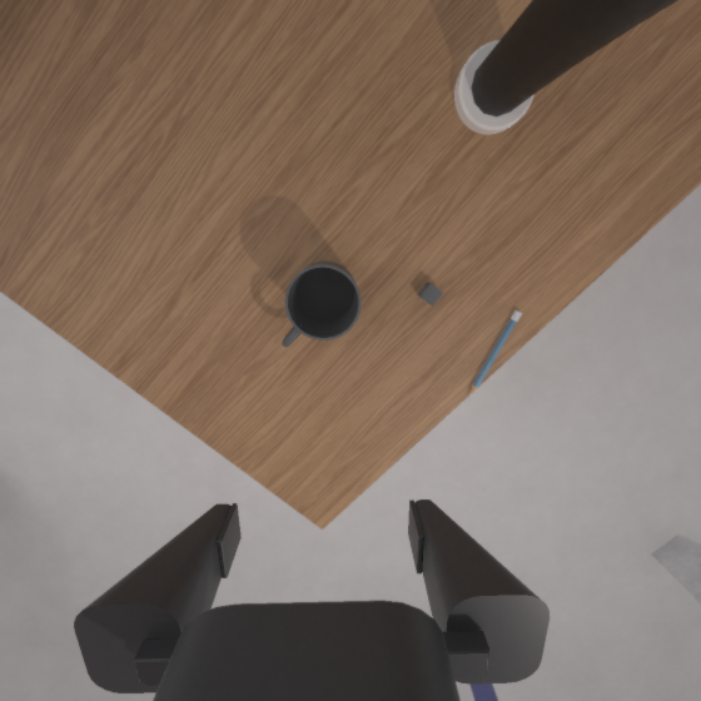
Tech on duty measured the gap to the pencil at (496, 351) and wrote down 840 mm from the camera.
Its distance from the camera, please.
840 mm
